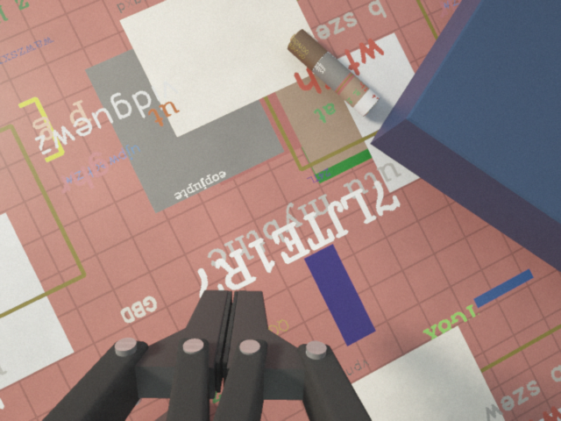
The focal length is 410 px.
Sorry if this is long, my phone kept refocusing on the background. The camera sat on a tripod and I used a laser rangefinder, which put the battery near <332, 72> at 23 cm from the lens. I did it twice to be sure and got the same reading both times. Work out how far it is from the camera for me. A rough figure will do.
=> 23 cm.
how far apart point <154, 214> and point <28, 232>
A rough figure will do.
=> 7 cm.
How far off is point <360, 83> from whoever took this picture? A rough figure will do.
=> 23 cm.
